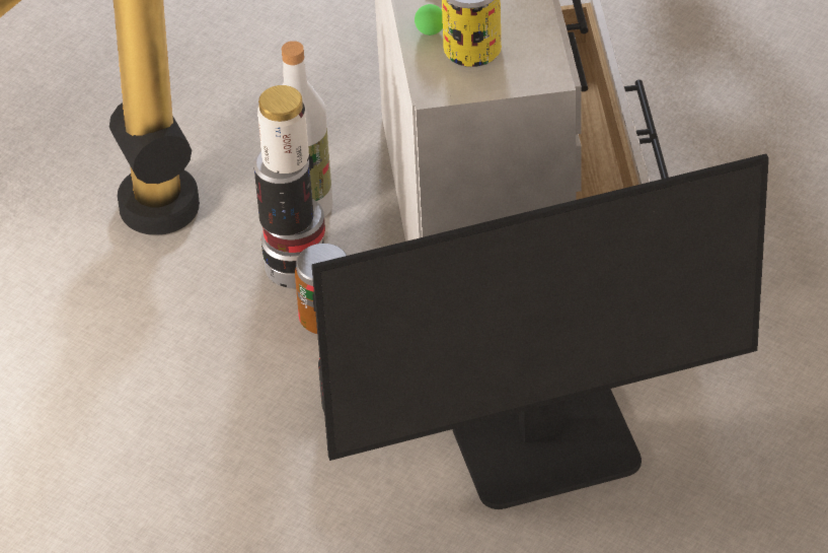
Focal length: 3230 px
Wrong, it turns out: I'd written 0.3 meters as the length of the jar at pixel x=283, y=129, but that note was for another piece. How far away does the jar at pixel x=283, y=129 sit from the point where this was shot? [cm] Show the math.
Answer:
Actual size ≈ 12.1 cm
Opposite edges: (278, 85), (287, 173)
Apparent size = √((287 − 278)² + (173 − 85)²) = 88 px
Distance from the camera = focal length × actual size ÷ apparent size = 3230 × 12.1 ÷ 88 = 444.1 cm
